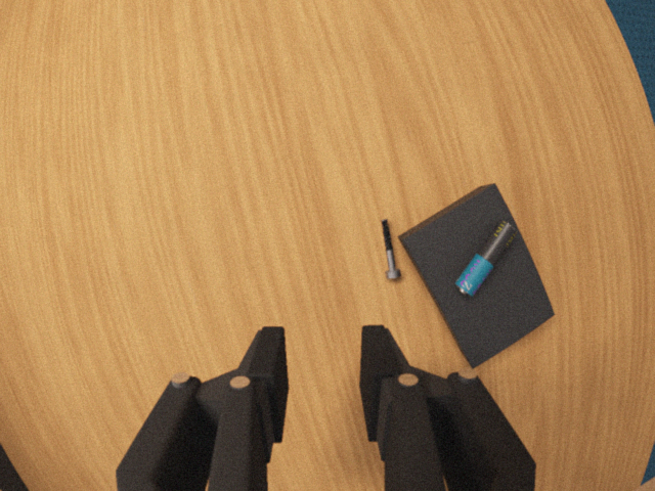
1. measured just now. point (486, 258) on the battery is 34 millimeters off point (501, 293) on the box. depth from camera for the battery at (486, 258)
It's 187 millimeters away.
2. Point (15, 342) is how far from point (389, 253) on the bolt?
It comes to 481 millimeters.
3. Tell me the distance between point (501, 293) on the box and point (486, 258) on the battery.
34 millimeters
